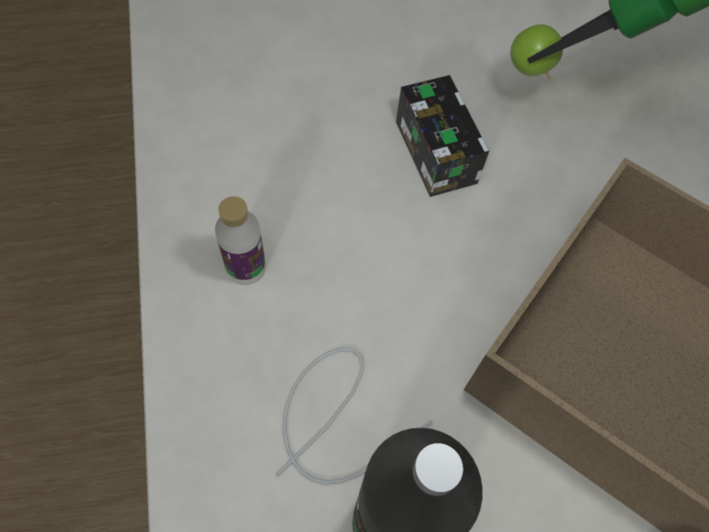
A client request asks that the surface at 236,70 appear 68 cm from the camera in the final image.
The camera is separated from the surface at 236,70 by 97.9 cm.
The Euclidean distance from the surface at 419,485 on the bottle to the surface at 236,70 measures 71 cm.
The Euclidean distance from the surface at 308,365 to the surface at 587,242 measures 38.4 cm.
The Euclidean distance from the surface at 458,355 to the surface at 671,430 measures 24.8 cm.
